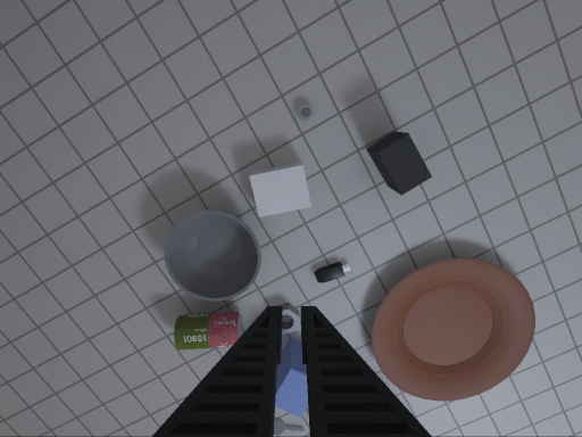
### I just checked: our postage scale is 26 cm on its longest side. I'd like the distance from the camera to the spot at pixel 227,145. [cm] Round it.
32 cm

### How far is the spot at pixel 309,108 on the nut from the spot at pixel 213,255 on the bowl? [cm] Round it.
16 cm

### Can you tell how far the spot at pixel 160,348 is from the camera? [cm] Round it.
37 cm

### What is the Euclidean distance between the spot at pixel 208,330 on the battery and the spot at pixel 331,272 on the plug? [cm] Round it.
13 cm

